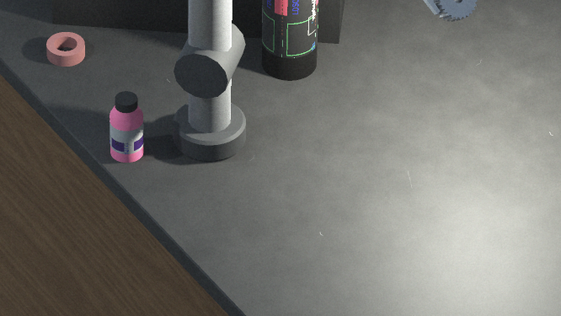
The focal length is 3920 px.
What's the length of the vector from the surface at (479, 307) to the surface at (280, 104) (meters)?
Approximately 0.48m.
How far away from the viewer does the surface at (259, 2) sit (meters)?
Approximately 5.39m.
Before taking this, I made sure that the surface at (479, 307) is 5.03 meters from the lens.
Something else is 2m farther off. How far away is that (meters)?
7.03m.
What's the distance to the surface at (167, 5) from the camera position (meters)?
Approximately 5.42m.
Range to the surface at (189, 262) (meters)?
Approximately 5.1m.
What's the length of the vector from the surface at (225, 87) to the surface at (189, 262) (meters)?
Approximately 0.24m.
